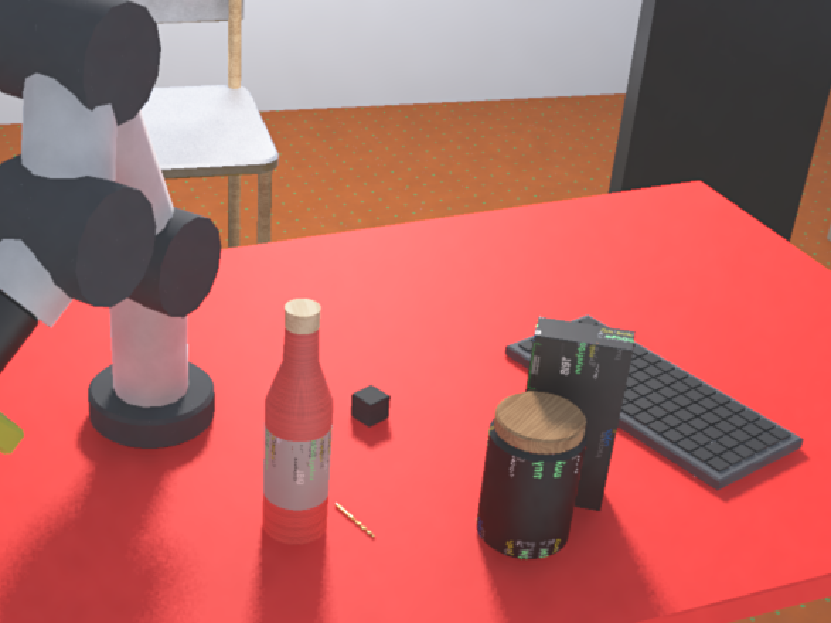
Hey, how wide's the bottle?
58 millimeters

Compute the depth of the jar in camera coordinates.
1145 millimeters

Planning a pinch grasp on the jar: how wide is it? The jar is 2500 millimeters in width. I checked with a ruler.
About 83 millimeters, going by the photo. Is 2500 millimeters a typo?

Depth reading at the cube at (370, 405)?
1356 millimeters

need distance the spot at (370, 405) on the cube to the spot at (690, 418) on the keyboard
330 millimeters

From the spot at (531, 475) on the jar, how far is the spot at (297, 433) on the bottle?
204 millimeters

